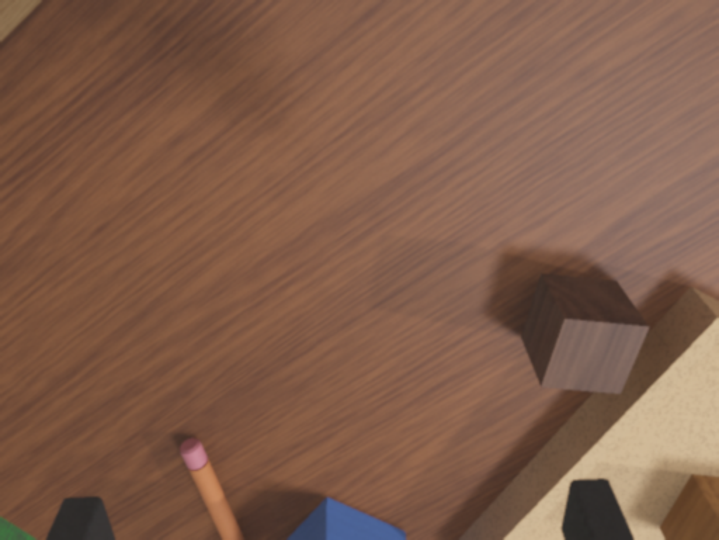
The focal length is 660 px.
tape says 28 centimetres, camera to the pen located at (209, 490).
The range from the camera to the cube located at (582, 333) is 22 centimetres.
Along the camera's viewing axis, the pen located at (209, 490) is 28 centimetres out.
